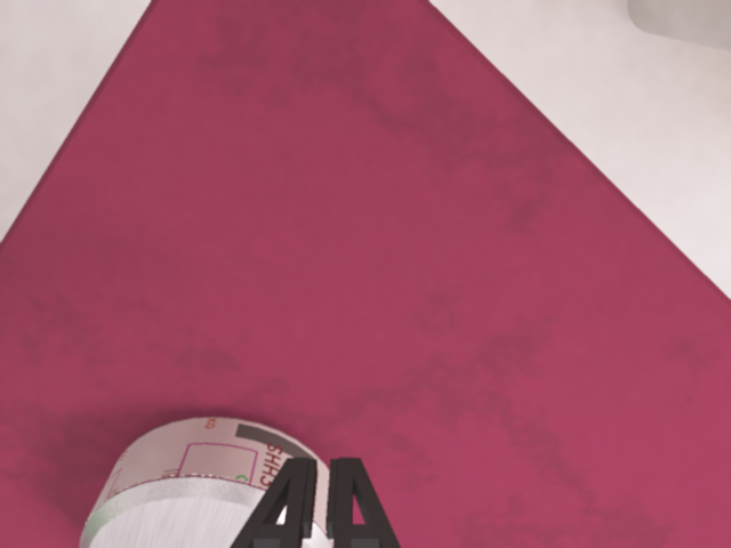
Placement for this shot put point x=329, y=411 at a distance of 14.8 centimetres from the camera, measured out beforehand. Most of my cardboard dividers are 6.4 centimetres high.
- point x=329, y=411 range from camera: 14.8 centimetres
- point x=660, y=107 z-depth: 61.1 centimetres
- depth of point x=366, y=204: 12.2 centimetres
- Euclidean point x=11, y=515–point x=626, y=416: 17.2 centimetres
